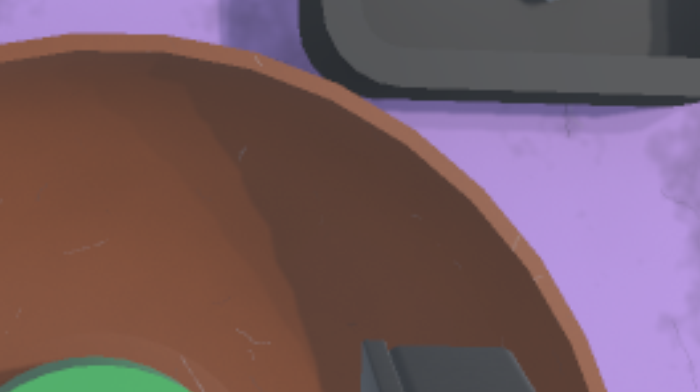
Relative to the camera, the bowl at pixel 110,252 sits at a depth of 259 mm.
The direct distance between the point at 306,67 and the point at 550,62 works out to 49 mm.
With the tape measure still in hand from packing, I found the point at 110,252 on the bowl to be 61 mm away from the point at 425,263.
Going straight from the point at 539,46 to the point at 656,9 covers 28 mm.
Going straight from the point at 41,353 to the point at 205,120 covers 58 mm.
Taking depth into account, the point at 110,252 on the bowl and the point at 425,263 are 61 mm apart.
